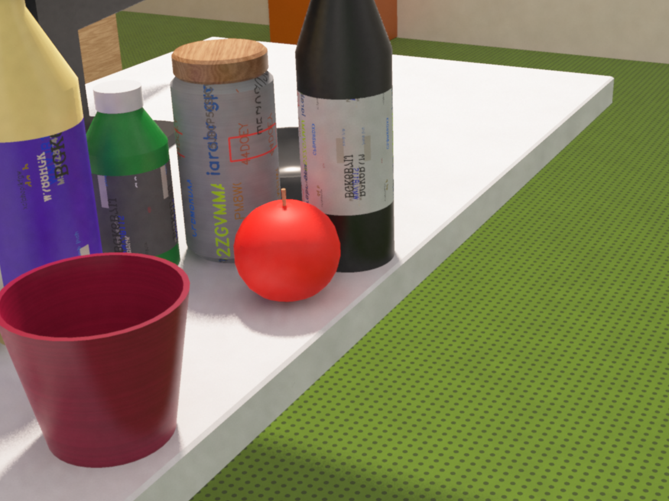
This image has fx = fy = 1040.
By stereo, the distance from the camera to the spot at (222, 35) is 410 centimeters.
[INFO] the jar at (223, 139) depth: 64.7 centimeters
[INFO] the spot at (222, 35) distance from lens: 410 centimeters
